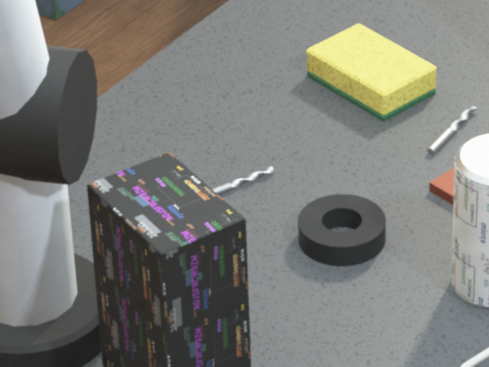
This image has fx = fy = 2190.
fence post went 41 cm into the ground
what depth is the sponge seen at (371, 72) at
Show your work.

Physical size: about 10.6 cm
Edges: (319, 43), (422, 101)
Size in pixels = sqrt((422 - 319)^2 + (101 - 43)^2) = 118 px
Distance = focal length * physical size / size in pixels = 2190 * 10.6 / 118 = 196.7 cm
